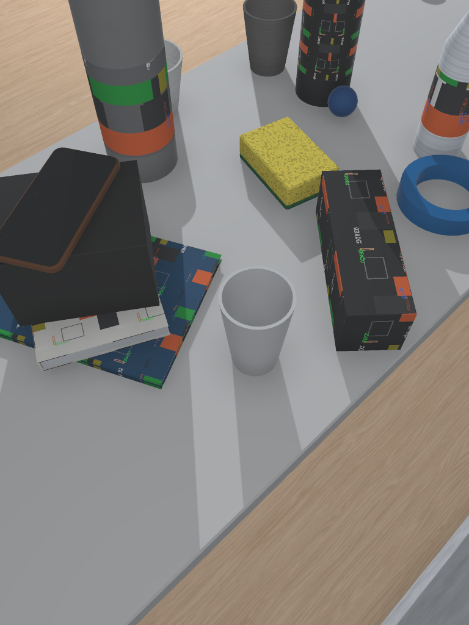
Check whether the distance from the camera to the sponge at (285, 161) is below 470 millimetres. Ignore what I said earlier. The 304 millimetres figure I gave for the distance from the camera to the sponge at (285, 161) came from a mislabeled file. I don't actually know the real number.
No.
